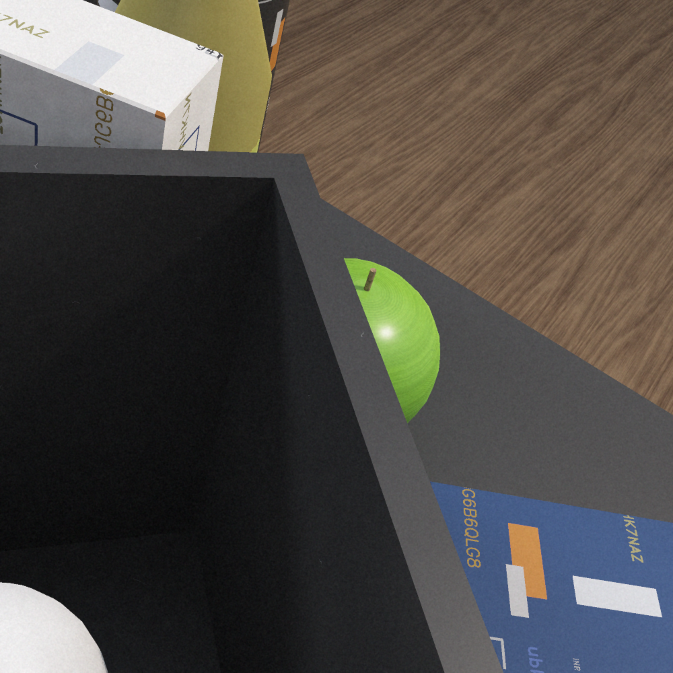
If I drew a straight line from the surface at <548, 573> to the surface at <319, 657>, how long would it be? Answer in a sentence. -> In the real scene, the surface at <548, 573> and the surface at <319, 657> are separated by 11.3 cm, point to point.
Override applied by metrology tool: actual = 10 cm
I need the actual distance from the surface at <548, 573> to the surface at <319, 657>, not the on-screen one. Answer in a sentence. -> The 3D distance between the surface at <548, 573> and the surface at <319, 657> comes to 10 cm.
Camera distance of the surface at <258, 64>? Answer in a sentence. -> Along the camera's viewing axis, the surface at <258, 64> is 28.4 cm out.
